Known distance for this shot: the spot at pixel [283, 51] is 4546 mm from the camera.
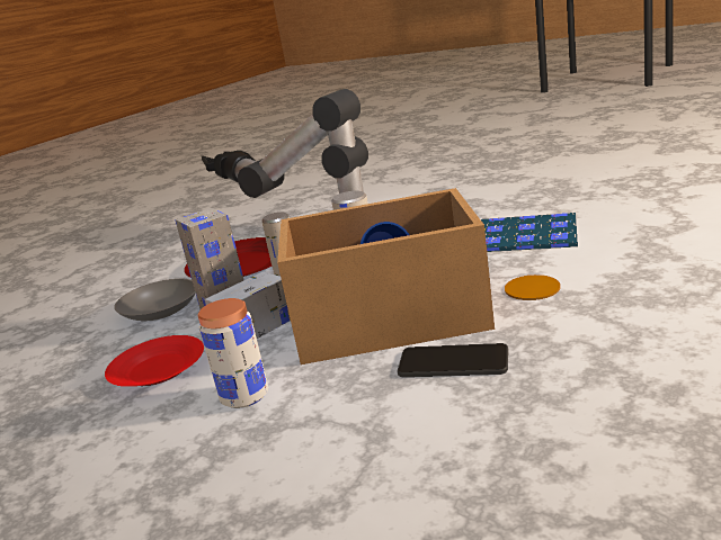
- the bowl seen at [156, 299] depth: 1208 mm
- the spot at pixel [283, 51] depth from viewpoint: 4546 mm
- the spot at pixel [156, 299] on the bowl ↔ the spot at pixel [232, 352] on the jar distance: 438 mm
